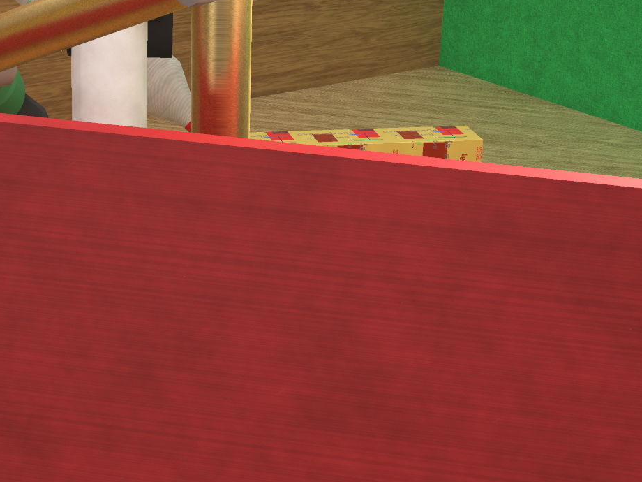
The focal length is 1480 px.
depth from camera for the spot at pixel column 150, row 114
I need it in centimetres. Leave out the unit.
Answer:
193.4
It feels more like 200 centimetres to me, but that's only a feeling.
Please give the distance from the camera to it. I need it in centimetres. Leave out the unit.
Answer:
193.4
